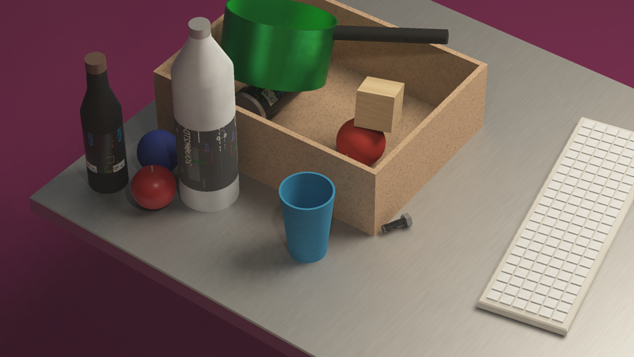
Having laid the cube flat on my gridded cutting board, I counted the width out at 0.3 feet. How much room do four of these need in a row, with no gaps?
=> 1.2 feet
